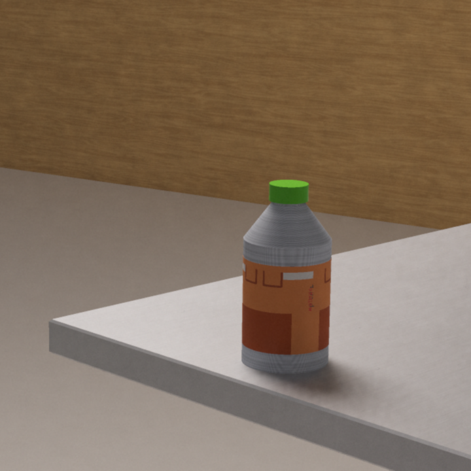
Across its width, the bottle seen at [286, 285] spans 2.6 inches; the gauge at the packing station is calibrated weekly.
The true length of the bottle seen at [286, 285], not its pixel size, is 5.7 inches.
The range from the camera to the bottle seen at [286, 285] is 45.5 inches.
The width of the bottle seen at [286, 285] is 2.6 inches.
